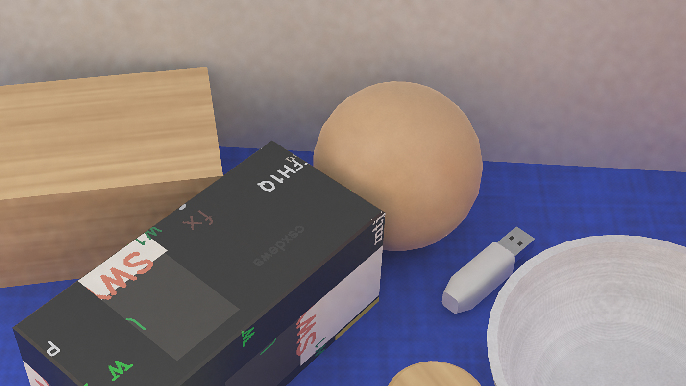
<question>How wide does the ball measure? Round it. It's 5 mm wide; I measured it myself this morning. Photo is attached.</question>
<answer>That 5 mm doesn't fit this picture. I'd estimate 5 centimeters.</answer>
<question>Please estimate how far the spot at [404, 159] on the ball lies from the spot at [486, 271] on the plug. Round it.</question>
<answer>5 centimeters.</answer>
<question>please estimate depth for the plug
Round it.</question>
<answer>35 centimeters.</answer>
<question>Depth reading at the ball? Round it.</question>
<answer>33 centimeters.</answer>
